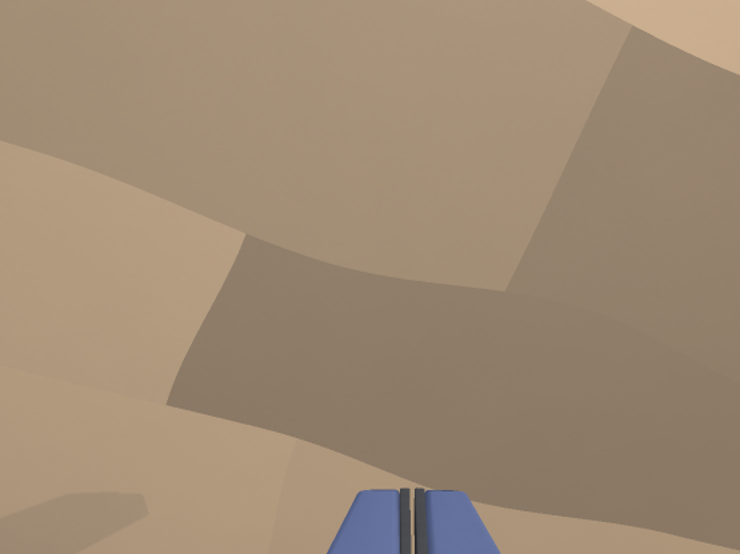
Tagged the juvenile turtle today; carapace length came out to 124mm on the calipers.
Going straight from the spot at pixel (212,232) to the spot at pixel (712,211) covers 92mm.
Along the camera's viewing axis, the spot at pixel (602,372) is 136mm out.
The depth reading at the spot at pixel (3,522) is 158mm.
